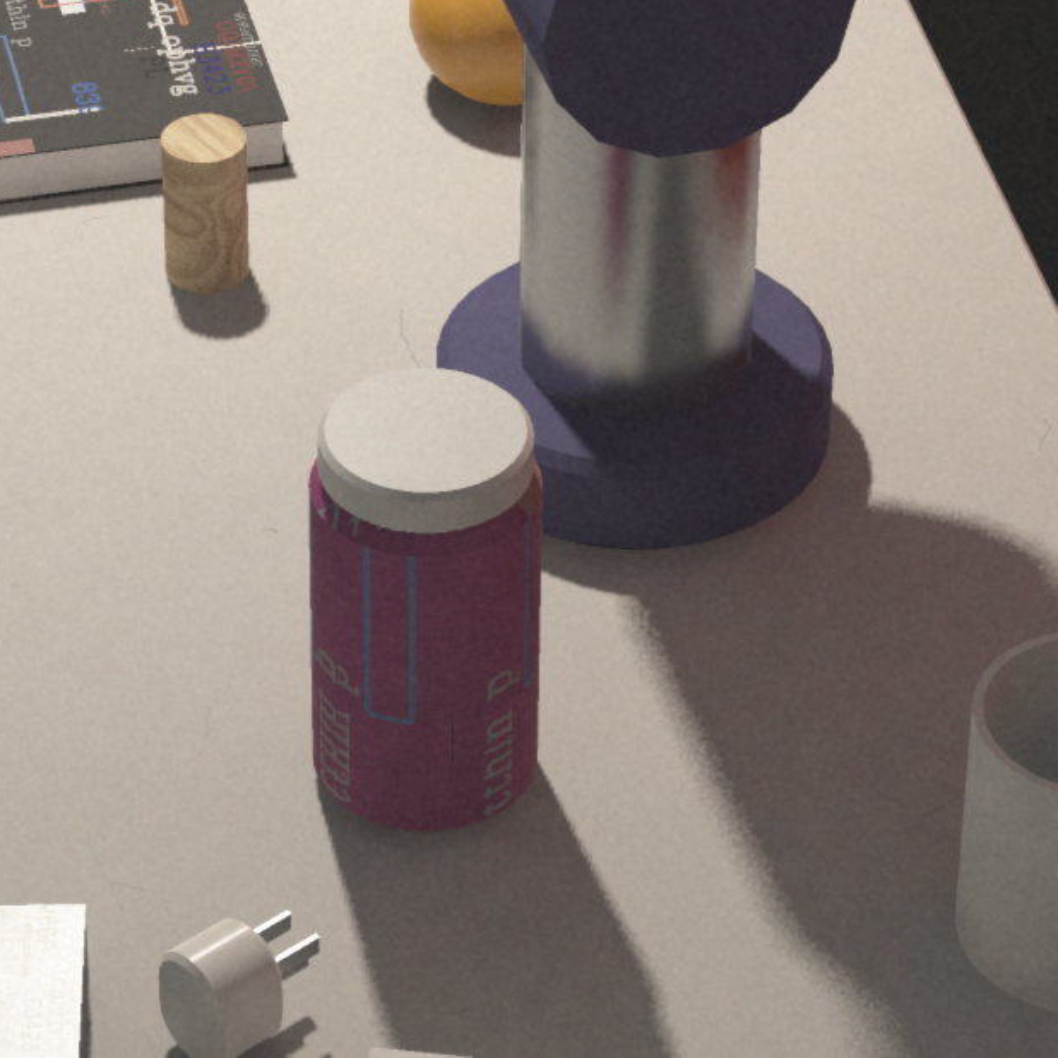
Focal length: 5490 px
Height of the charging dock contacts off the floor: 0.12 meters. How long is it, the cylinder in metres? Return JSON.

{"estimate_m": 0.06}

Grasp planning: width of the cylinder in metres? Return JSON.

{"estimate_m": 0.03}

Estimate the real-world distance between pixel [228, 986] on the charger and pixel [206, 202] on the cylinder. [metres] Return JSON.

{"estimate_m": 0.37}

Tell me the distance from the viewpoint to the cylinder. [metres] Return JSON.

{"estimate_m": 1.84}

